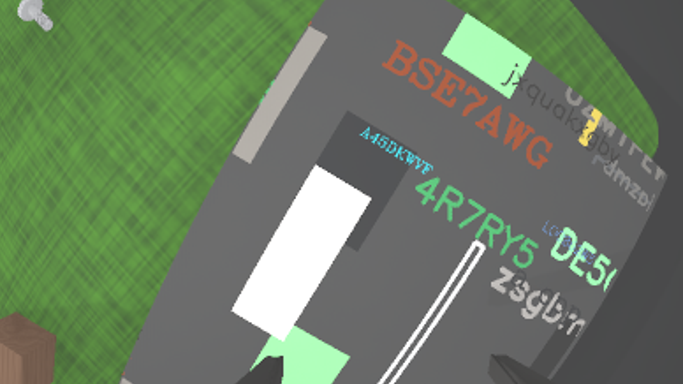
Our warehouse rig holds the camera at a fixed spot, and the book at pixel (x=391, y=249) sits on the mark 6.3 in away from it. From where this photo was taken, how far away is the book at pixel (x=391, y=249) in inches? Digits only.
6.3
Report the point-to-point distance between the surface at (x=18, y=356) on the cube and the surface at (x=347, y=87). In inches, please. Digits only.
8.3
